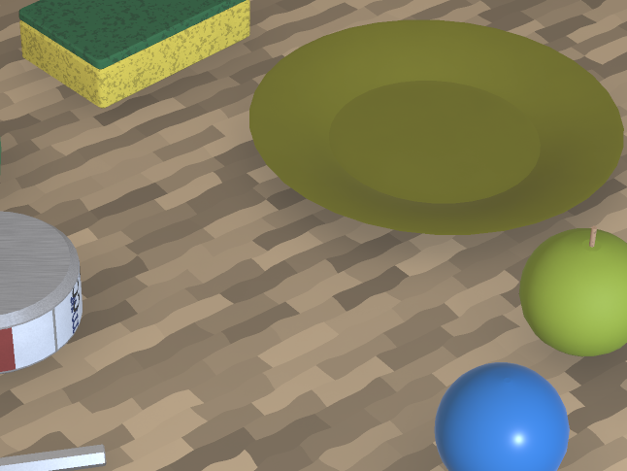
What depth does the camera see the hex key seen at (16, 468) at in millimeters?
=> 799mm
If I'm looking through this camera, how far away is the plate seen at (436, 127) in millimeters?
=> 1008mm
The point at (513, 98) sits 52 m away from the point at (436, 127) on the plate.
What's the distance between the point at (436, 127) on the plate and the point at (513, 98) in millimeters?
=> I think there's been a mix-up: it looks like 52mm, not 52 m.
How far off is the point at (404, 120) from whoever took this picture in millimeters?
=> 1013mm
